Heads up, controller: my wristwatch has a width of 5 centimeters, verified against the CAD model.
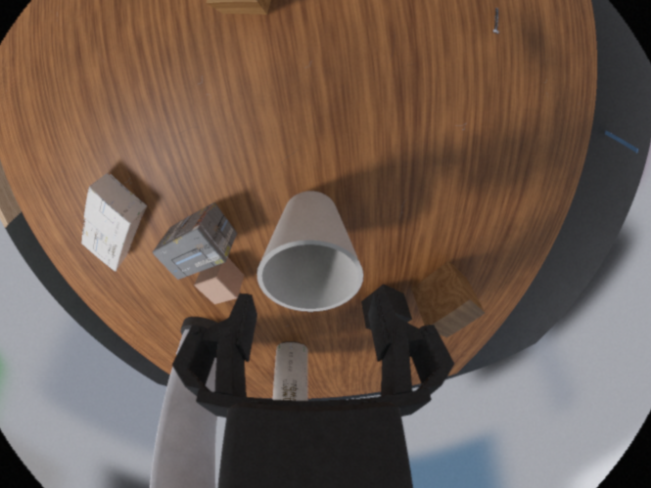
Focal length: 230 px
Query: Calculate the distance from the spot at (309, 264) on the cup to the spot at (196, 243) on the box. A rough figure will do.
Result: Approximately 10 centimeters.
